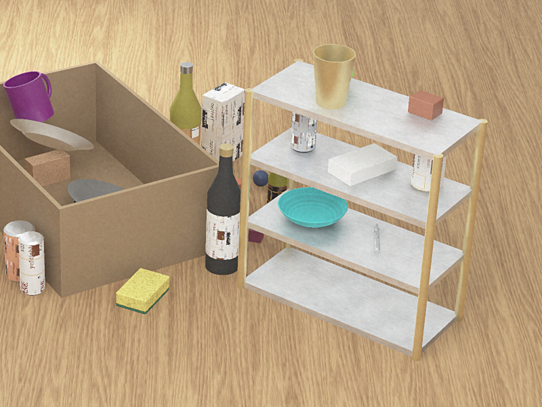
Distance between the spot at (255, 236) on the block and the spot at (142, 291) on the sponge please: They're about 1.2 ft apart.
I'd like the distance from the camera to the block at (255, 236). Looks like 12.3 ft.
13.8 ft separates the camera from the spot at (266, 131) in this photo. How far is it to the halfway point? Going by the figure you gave, it's 6.9 ft.
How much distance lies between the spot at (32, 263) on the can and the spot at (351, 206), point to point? I get 2.7 ft.
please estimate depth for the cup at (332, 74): It's 10.6 ft away.
